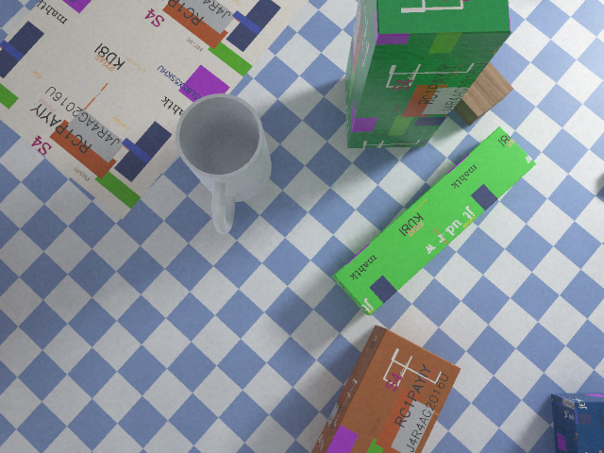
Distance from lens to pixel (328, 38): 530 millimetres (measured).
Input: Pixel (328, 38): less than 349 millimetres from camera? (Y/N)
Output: N
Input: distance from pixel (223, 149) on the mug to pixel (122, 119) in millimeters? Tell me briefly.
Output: I get 106 millimetres.
